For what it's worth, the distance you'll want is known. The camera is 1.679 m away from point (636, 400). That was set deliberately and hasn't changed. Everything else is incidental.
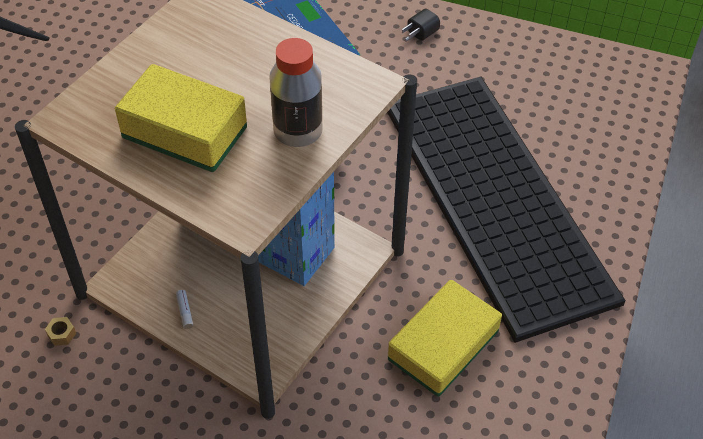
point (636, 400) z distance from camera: 1.679 m
